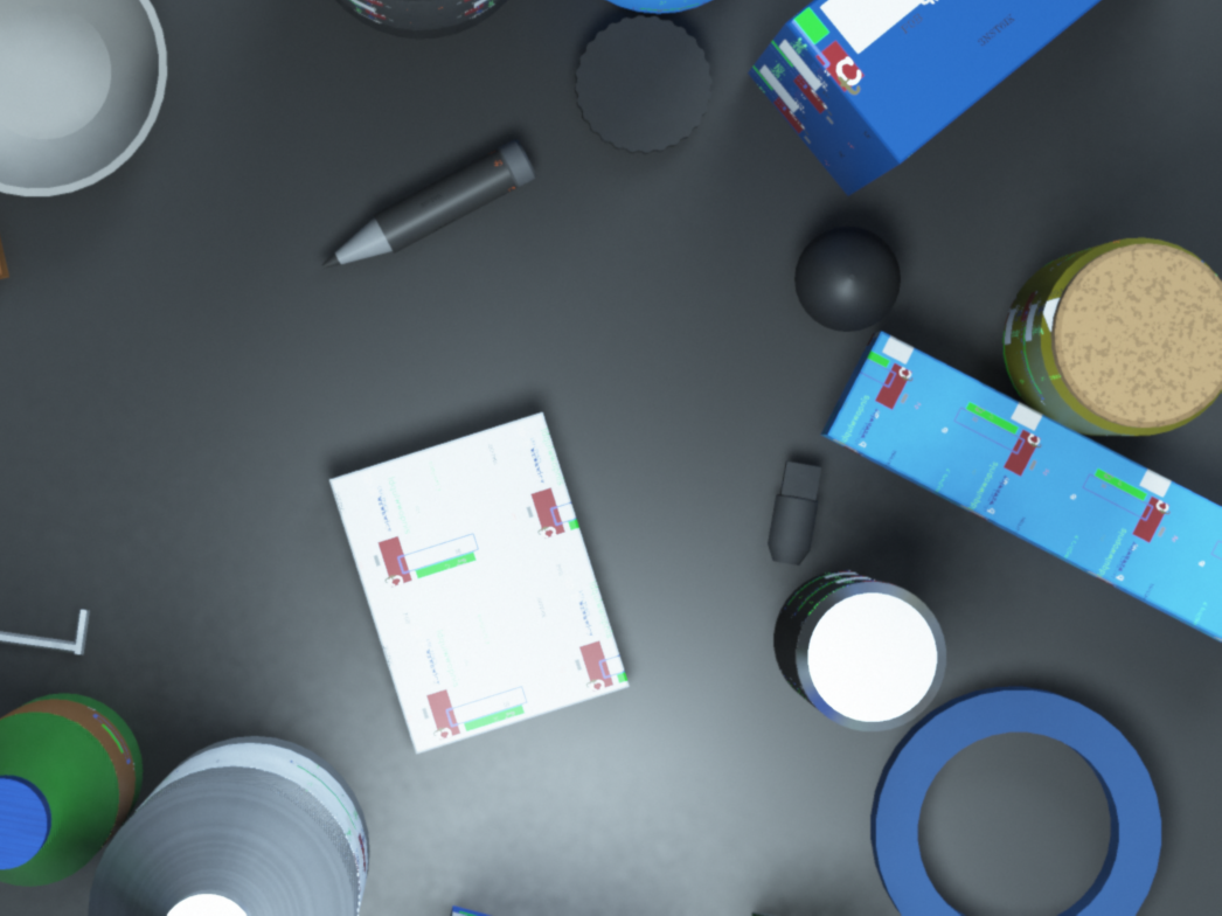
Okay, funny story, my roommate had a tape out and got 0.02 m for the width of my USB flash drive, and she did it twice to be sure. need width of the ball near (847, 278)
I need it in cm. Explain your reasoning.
Distance ~ 171.9 cm
Opposite edges: (795, 279), (900, 279)
Apparent size = 900 - 795 = 105 px
Focal length ~ 4590 px
True size = distance * apparent size / focal length = 171.9 * 105 / 4590 = 3.9 cm
